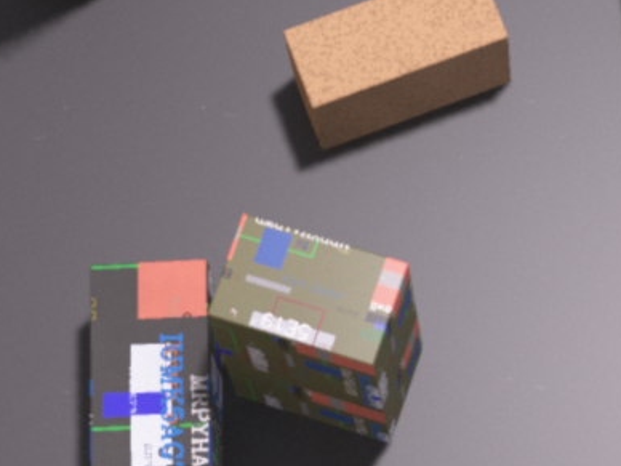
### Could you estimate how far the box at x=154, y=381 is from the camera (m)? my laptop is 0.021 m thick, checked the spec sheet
1.93 m

